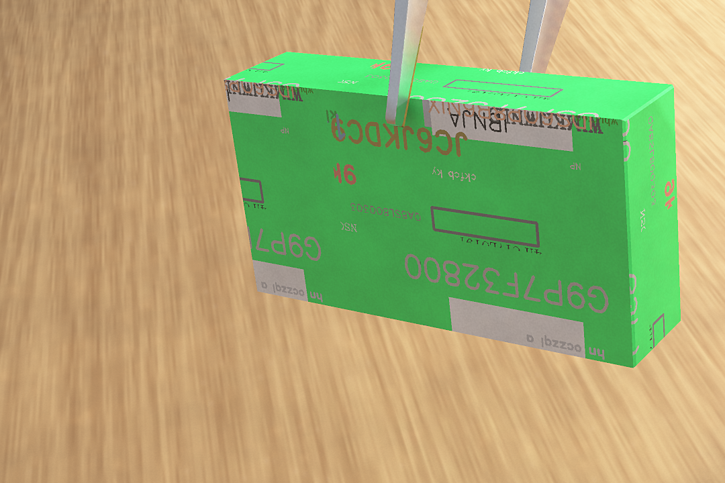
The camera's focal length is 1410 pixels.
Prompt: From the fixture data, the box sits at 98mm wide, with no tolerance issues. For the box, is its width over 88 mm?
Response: Yep.

